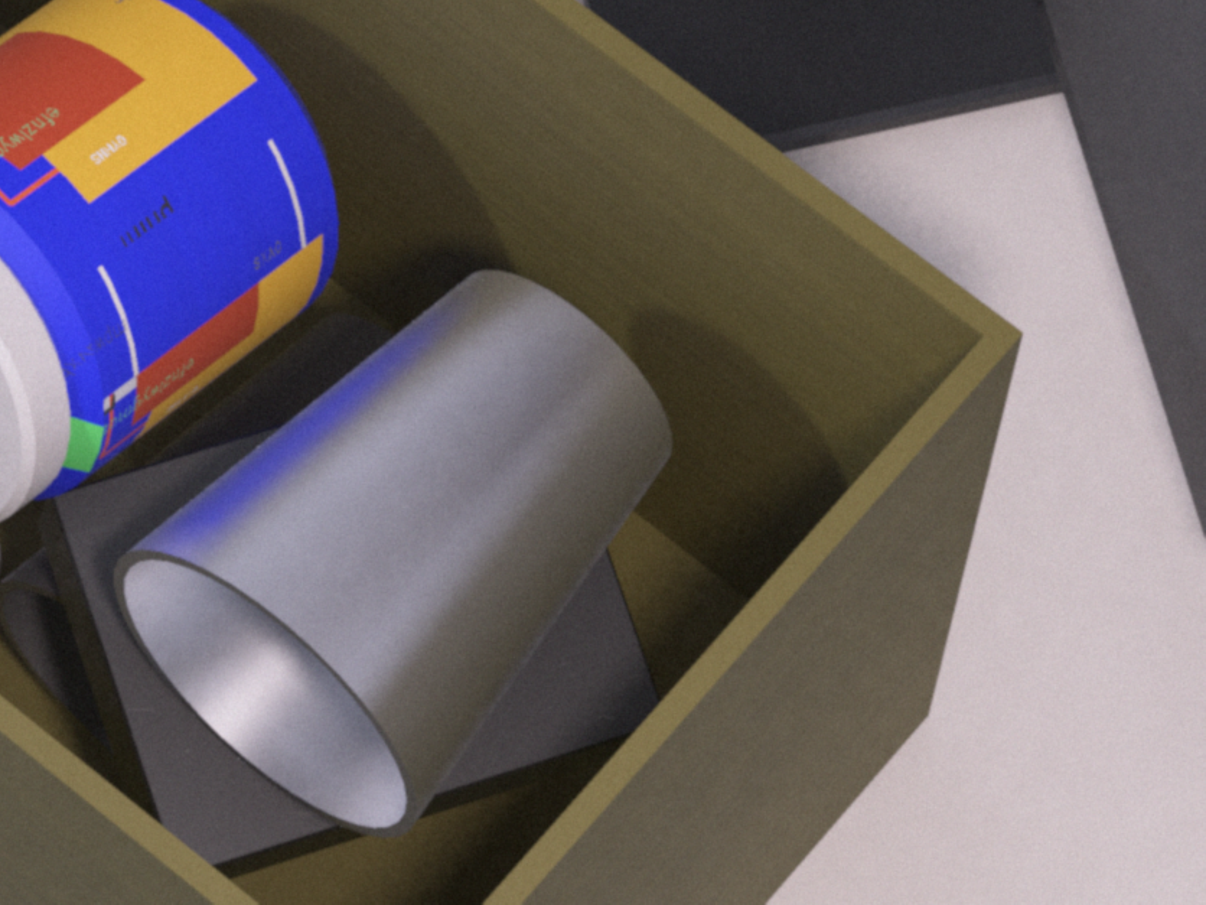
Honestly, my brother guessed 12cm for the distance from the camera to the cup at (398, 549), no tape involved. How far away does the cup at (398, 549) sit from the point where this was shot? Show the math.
True span ≈ 7.1 cm
Opposite edges: (269, 438), (545, 631)
Apparent span = √((545 − 269)² + (631 − 438)²) = 337 px
Focal length ≈ 6470 px
Depth = focal length × true span / apparent span = 6470 × 7.1 / 337 = 136.3 cm
